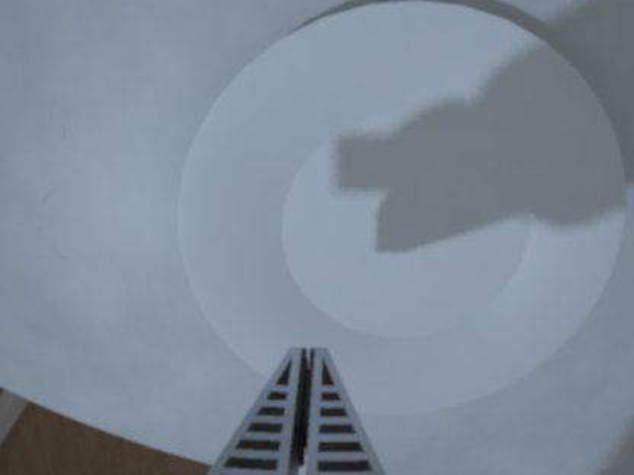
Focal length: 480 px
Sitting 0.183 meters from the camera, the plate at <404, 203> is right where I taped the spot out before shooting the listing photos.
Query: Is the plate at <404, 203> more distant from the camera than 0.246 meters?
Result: no
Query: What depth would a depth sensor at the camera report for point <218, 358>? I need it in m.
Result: about 0.23 meters
